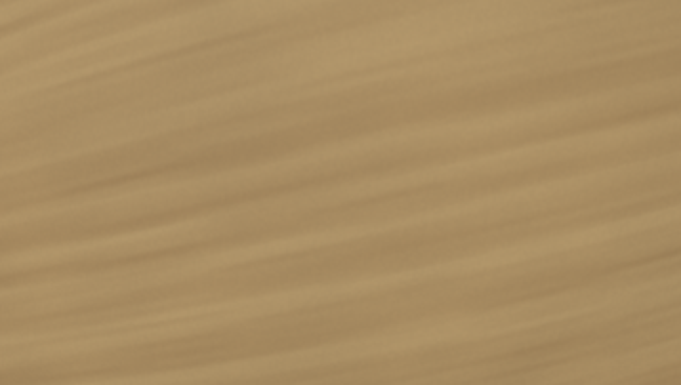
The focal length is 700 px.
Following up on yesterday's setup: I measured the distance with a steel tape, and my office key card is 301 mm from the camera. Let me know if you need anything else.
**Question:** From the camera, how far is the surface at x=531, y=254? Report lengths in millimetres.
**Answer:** 108 mm

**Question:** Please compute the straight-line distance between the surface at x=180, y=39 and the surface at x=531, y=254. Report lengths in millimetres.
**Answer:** 64 mm

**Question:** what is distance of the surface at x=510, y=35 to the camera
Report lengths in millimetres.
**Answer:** 99 mm

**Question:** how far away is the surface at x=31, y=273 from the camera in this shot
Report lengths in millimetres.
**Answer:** 116 mm

